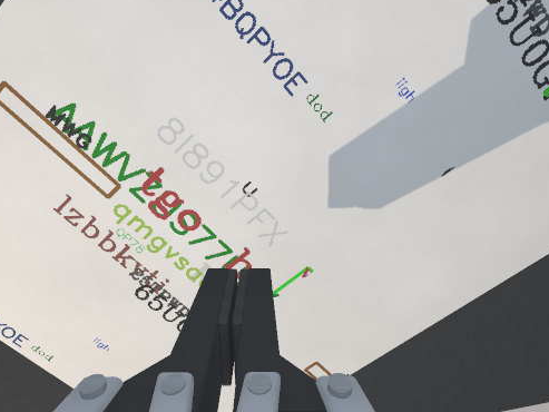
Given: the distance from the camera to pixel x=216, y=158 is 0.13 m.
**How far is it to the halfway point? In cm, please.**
Going by the figure you gave, it's 6.5 cm.

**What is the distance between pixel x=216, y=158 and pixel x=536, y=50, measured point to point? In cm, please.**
It comes to 11.7 cm.

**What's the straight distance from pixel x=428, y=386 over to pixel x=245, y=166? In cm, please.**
It comes to 14.7 cm.

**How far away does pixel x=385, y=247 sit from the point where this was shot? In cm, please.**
It's 14.4 cm away.

